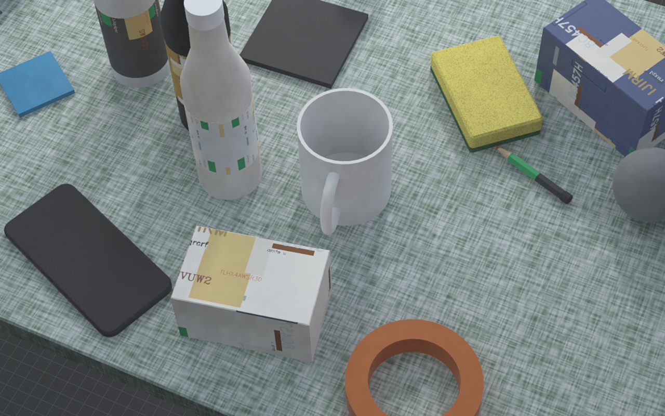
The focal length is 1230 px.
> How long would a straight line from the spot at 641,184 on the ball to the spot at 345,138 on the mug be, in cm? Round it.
Approximately 27 centimetres
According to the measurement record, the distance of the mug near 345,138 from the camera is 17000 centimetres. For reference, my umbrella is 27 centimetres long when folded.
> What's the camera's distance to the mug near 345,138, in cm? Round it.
About 114 centimetres, going by the photo. Is 17000 centimetres a typo?
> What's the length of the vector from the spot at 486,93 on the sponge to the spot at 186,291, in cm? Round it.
Approximately 36 centimetres
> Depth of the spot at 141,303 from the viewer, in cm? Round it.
Approximately 107 centimetres
